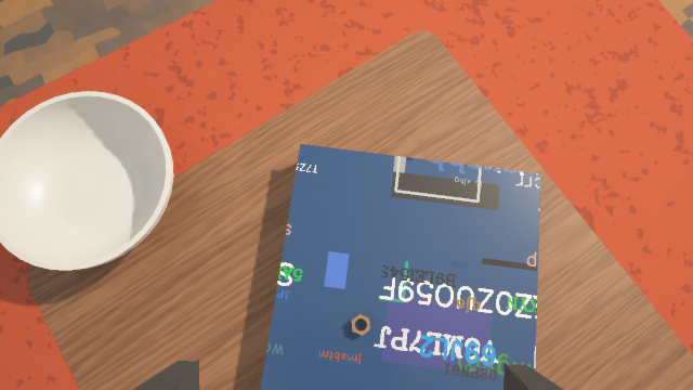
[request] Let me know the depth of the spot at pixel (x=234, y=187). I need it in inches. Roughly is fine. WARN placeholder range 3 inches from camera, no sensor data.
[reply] ~12 inches
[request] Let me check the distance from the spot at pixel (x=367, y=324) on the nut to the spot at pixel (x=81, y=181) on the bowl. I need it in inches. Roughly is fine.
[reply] ~8 inches
